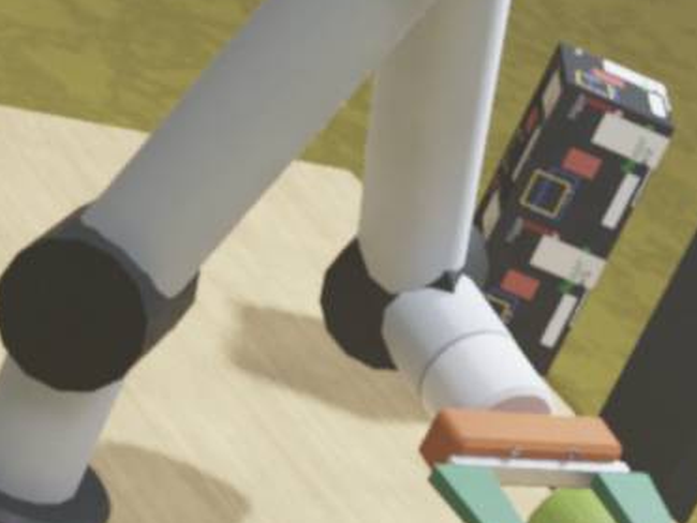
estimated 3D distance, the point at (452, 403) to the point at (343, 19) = 23 centimetres.
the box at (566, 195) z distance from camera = 149 centimetres.
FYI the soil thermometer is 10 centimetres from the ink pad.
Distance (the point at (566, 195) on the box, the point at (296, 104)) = 44 centimetres.
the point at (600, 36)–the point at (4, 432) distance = 411 centimetres.
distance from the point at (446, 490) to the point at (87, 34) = 282 centimetres.
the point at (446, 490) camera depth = 116 centimetres.
